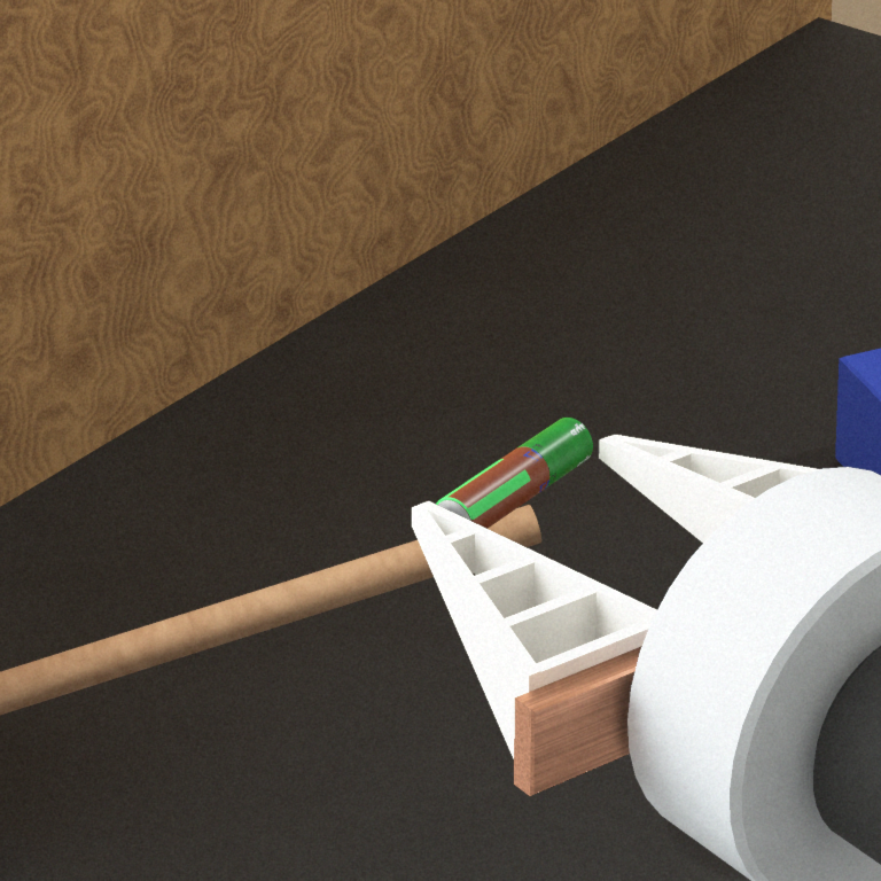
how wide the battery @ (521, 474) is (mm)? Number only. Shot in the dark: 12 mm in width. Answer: 10
